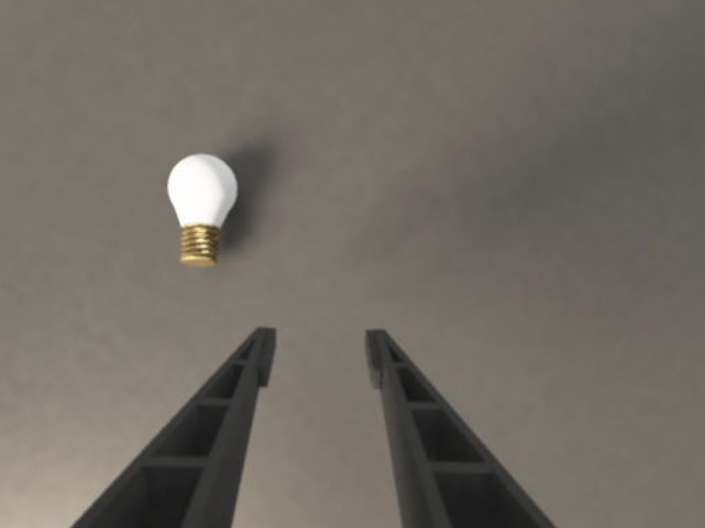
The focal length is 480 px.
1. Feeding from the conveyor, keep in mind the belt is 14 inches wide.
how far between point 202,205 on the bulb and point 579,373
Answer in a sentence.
A straight line from point 202,205 on the bulb to point 579,373 would be 5.2 inches long.
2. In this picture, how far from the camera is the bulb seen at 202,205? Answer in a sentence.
The camera sees the bulb seen at 202,205 at a depth of 5.8 inches.
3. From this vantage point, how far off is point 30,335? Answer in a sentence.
The range from the camera to point 30,335 is 6.1 inches.
